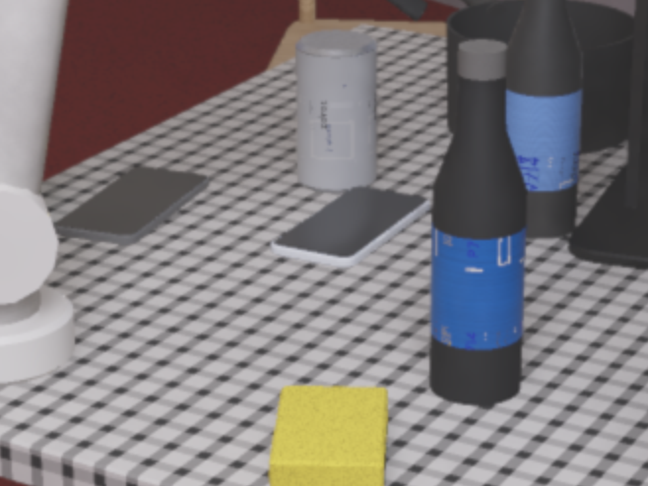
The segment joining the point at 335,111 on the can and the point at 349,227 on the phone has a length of 0.11 m.
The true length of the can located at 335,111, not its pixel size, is 0.13 m.
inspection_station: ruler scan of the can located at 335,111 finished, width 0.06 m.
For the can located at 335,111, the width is 0.06 m.
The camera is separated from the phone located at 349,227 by 1.49 m.
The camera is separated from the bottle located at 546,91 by 1.45 m.
